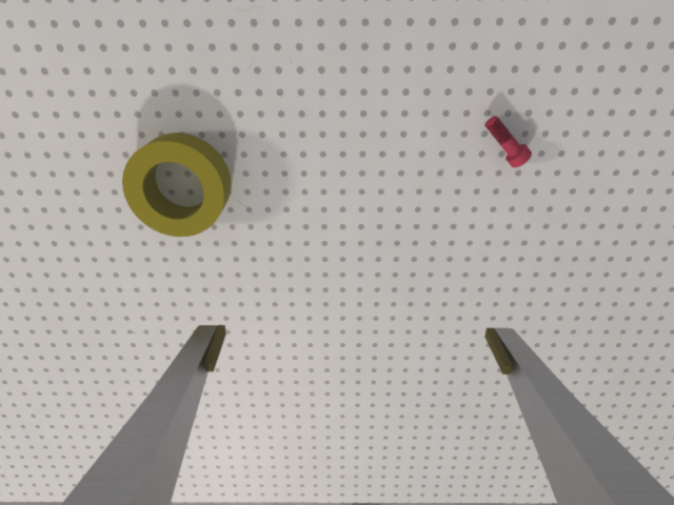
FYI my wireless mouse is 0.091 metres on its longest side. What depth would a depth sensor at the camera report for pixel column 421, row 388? 0.337 metres from the camera.
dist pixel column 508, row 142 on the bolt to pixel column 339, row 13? My estimate is 0.107 metres.
